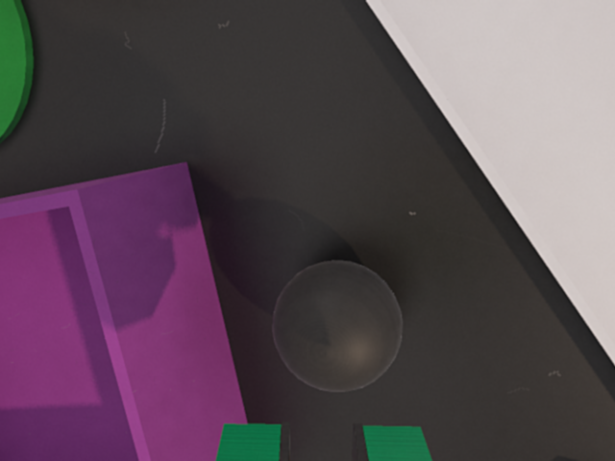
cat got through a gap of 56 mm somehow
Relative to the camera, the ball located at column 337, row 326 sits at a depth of 162 mm.
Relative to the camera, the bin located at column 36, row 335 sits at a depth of 238 mm.
